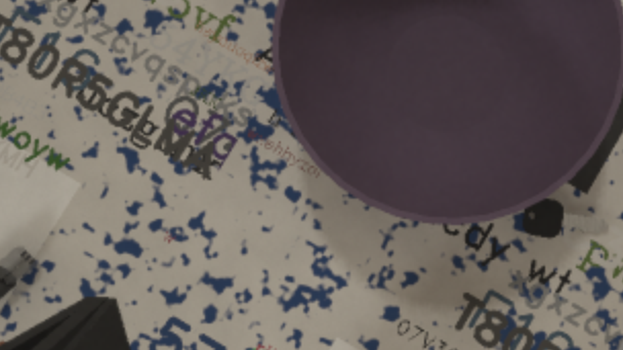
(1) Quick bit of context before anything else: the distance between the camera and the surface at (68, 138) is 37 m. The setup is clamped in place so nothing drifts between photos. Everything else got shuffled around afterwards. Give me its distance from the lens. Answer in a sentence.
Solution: About 36.6 centimeters, going by the photo. Is 37 m a typo?
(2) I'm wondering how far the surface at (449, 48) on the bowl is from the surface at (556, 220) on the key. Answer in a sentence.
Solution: That's roughly 10.5 centimeters.
